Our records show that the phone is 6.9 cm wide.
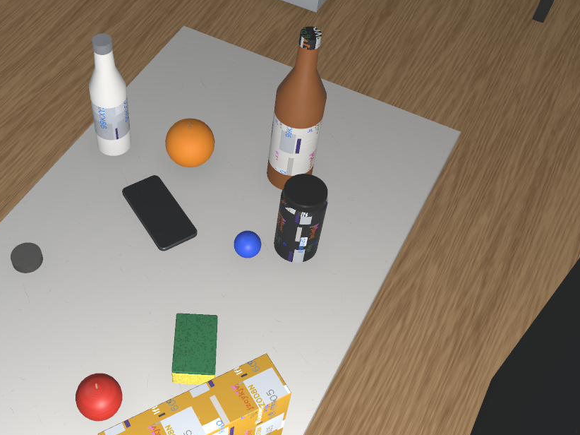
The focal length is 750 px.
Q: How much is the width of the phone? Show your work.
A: Real size = 6.9 cm, as given
Answer: 6.9 cm
